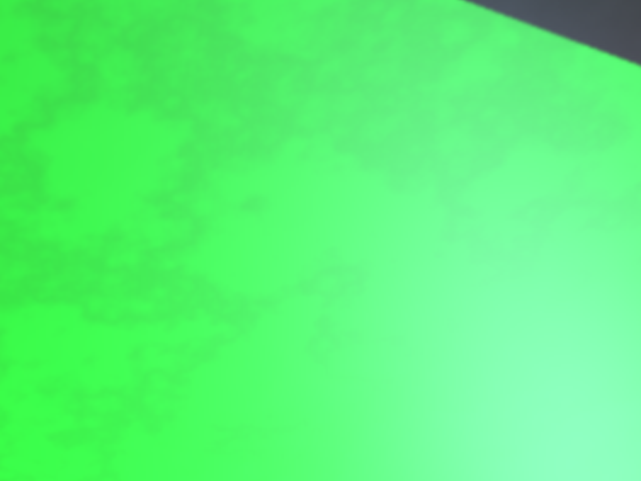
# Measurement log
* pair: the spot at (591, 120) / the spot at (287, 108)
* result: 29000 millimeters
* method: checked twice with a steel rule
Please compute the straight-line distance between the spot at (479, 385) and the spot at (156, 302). 167 millimeters
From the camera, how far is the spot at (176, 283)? 511 millimeters
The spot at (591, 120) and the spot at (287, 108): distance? About 114 millimeters, going by the photo. Is 29000 millimeters a typo?
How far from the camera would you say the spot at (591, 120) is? 482 millimeters
